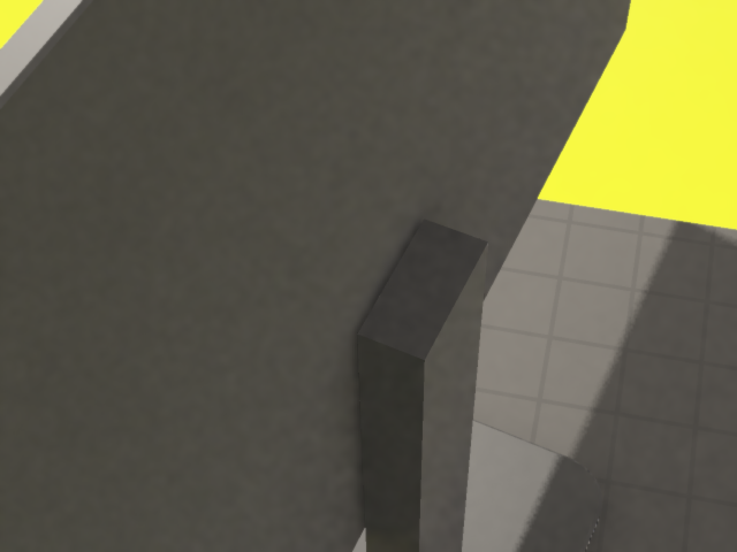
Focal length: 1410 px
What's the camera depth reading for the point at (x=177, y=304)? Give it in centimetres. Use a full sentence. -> The point at (x=177, y=304) sits 32.8cm from the camera.
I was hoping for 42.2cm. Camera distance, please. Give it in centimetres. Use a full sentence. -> In camera coordinates, the point at (x=177, y=304) has a depth of 32.8cm.
